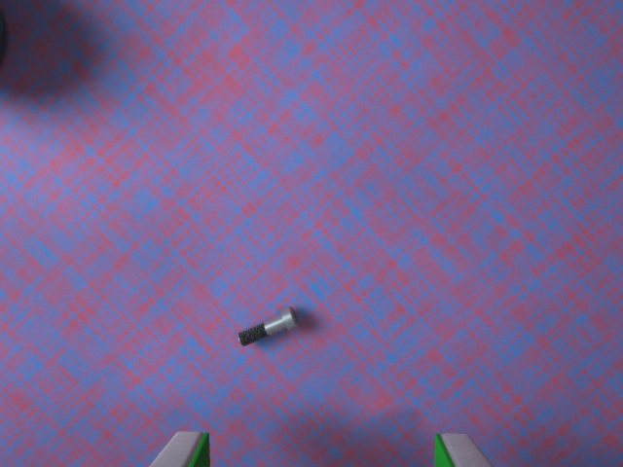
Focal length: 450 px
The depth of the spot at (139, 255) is 152 millimetres.
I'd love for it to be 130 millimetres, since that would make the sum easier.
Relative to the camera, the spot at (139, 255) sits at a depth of 152 millimetres.
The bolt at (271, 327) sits 147 millimetres from the camera.
